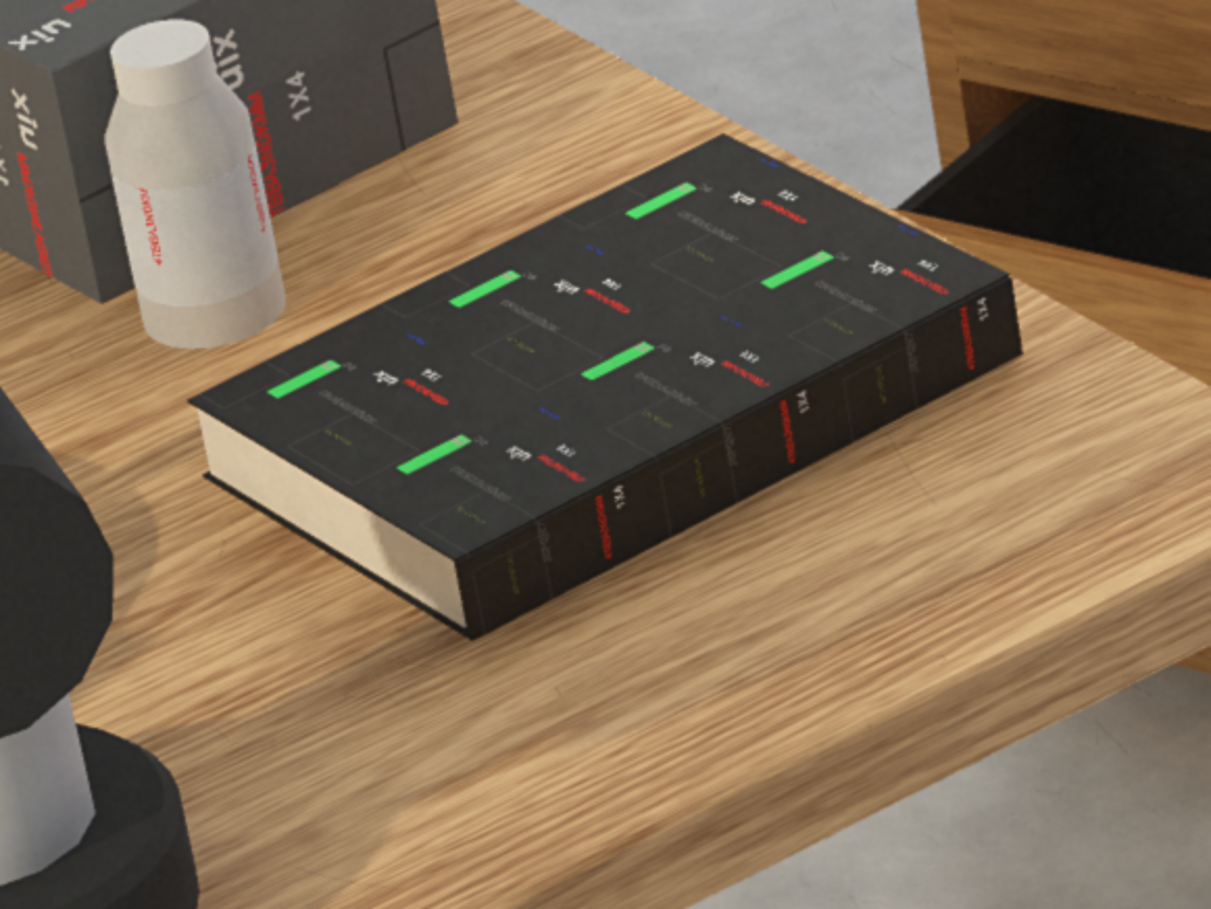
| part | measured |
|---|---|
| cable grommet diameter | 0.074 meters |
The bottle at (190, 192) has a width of 0.04 meters.
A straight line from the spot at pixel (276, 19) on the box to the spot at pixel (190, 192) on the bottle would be 0.09 meters long.
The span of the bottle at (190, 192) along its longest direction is 0.1 meters.
